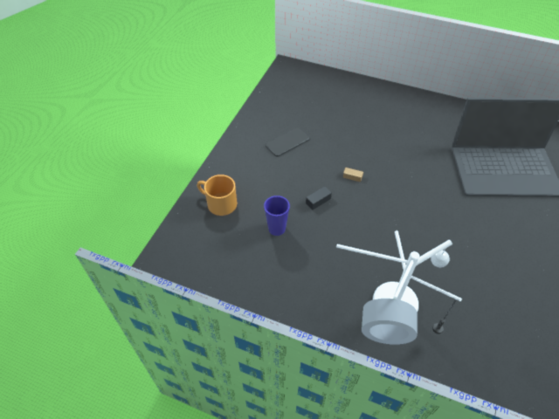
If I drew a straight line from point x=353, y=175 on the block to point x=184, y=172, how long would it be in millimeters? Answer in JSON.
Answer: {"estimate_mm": 1302}
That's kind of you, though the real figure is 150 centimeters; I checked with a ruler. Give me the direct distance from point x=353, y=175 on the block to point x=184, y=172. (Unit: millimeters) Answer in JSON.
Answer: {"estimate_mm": 1500}
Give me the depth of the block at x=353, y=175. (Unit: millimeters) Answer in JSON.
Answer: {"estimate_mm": 1710}
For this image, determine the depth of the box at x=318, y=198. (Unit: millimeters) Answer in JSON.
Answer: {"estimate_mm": 1629}
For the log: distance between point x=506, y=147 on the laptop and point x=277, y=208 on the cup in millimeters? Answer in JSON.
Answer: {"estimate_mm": 925}
